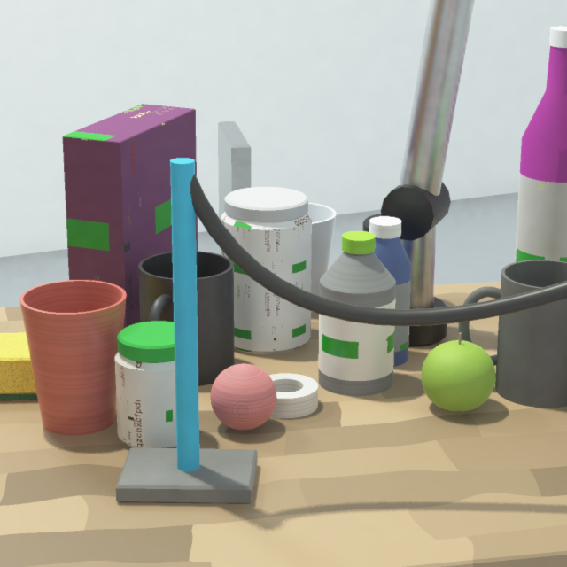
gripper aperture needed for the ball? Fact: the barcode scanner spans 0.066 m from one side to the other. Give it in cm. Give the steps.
Depth ≈ 124.2 cm
Edges: (211, 396), (275, 396)
Apparent size = 275 − 211 = 64 px
Focal length ≈ 1470 px
Actual size = depth × apparent size ÷ focal length = 124.2 × 64 ÷ 1470 = 5.4 cm
